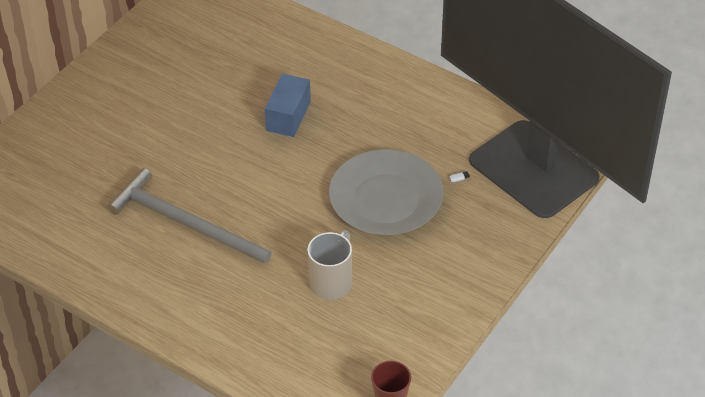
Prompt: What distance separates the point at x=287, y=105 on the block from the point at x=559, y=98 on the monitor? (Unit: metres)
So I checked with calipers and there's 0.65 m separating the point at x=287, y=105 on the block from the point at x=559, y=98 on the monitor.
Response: 0.65 m

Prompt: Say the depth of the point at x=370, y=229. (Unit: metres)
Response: 3.44 m

